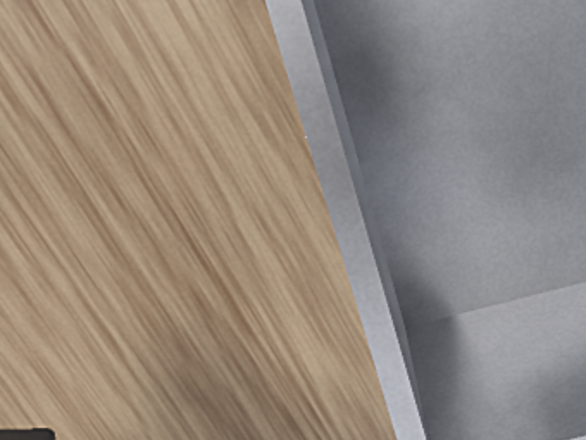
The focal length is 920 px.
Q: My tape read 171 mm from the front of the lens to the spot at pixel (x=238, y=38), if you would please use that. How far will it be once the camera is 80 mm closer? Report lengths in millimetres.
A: 91 mm.
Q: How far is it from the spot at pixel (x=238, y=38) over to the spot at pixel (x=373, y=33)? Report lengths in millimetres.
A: 25 mm.
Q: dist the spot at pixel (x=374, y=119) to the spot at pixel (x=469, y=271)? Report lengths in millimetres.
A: 38 mm.
